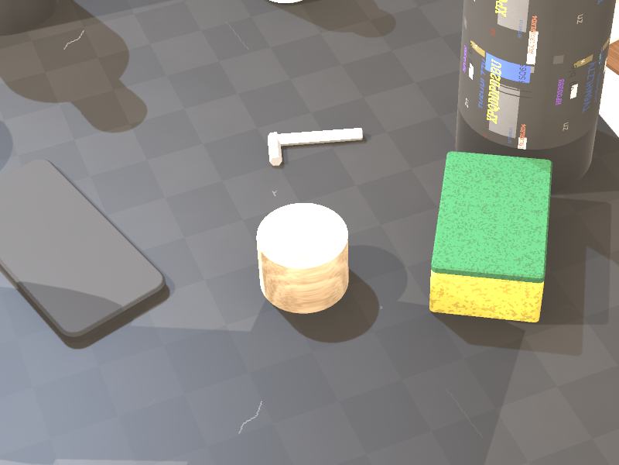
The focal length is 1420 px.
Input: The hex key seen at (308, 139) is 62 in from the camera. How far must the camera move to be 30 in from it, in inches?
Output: 32 in
